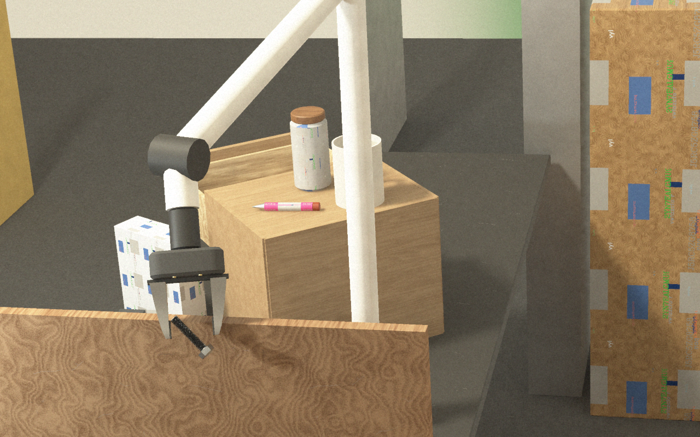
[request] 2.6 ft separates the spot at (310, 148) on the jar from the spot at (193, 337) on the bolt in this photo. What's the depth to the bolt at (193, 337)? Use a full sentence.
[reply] The bolt at (193, 337) has a depth from the camera of 6.6 ft.
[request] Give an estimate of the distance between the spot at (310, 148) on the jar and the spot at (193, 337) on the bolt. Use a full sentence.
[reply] From the spot at (310, 148) on the jar to the spot at (193, 337) on the bolt it is 2.6 ft.
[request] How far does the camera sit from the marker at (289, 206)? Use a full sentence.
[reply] The z-distance from the camera to the marker at (289, 206) is 8.9 ft.
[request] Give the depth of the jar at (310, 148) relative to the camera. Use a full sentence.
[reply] The range from the camera to the jar at (310, 148) is 9 ft.
